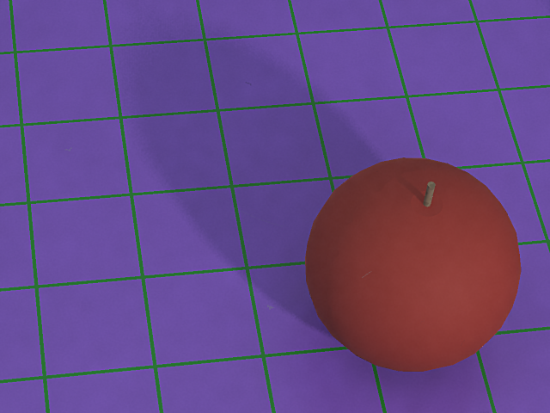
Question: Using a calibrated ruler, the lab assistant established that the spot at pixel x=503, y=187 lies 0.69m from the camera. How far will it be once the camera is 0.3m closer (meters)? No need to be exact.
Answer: 0.39m

